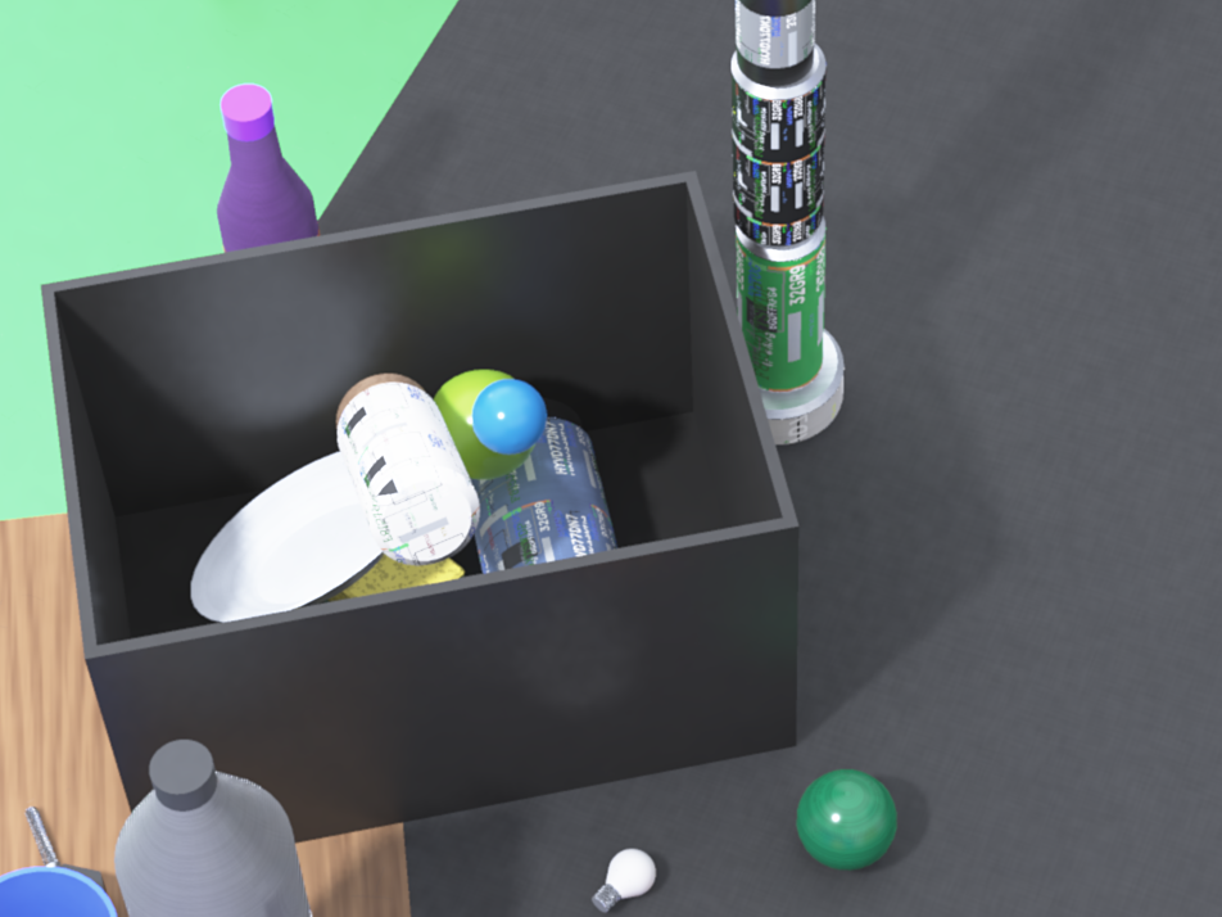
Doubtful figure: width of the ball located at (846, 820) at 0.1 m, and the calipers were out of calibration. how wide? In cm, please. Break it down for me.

Depth ≈ 181.0 cm
Endpoints: (797, 820), (896, 820)
Size in pixels = 896 − 797 = 99 px
Focal length ≈ 3240 px
True size = depth × size in pixels / focal length = 181.0 × 99 / 3240 = 5.5 cm
